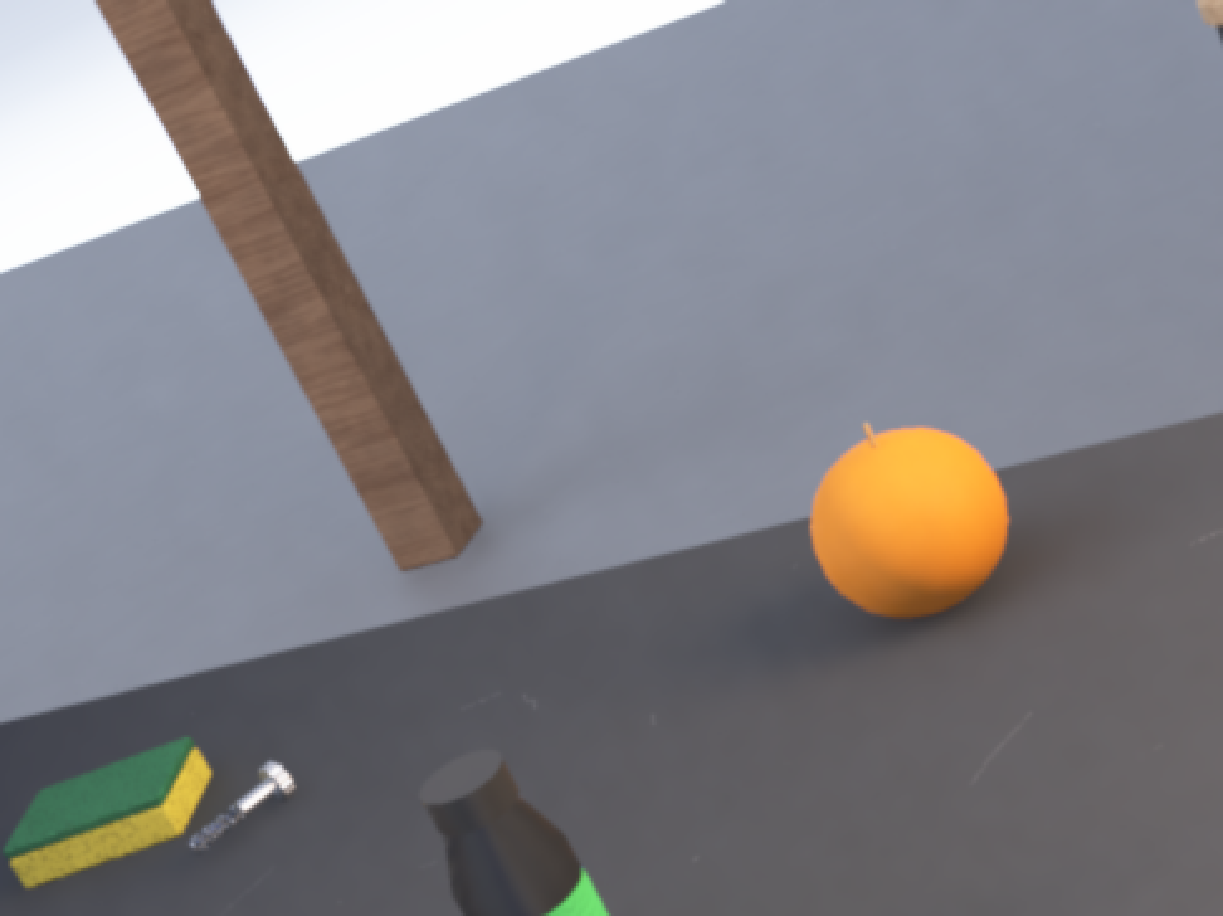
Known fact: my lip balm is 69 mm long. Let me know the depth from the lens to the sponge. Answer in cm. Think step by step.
True span: about 10.4 cm
Opposite edges: (3, 851), (209, 776)
Apparent span = sqrt((209 - 3)^2 + (851 - 776)^2) = 219 px
Focal length: about 2560 px
Depth = focal length * true span / apparent span = 2560 * 10.4 / 219 = 121.6 cm
